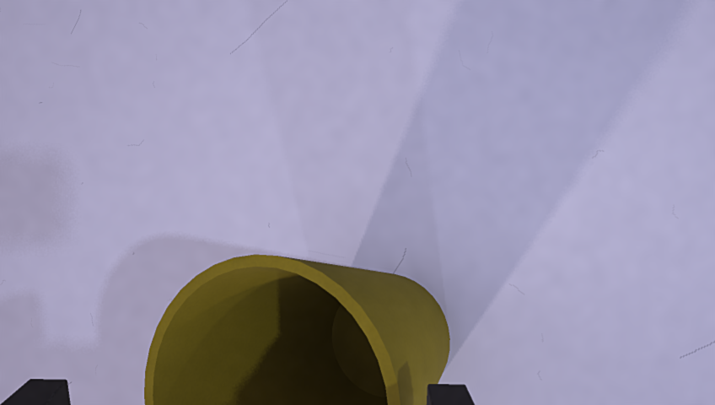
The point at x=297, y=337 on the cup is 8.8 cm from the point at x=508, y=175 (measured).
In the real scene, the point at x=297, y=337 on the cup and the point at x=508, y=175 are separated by 8.8 cm, point to point.
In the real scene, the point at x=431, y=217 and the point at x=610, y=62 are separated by 7.5 cm, point to point.
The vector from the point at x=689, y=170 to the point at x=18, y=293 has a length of 28.6 cm.
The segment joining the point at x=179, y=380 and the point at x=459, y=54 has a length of 13.6 cm.
